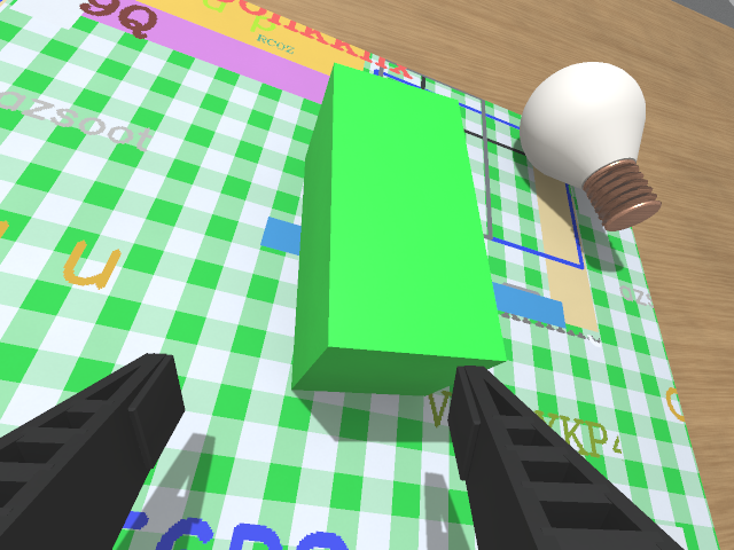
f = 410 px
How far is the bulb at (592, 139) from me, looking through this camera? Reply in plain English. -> It's about 19.3 centimetres away.
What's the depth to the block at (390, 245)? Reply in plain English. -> It's roughly 11.4 centimetres from the lens.
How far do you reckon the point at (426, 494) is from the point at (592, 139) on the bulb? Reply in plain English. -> Approximately 17.3 centimetres.
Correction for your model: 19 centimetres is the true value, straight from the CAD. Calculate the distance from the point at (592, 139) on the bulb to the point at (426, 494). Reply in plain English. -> 19 centimetres, as you mentioned.
